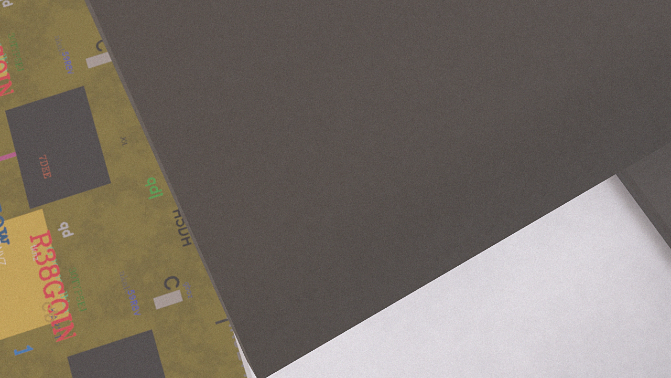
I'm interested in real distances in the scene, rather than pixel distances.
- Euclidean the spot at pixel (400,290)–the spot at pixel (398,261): 2.6 centimeters
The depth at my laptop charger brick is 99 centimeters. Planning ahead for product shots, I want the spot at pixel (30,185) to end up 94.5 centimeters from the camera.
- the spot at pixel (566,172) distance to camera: 49.2 centimeters
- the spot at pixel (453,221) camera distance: 47.4 centimeters
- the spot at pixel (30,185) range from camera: 138.3 centimeters
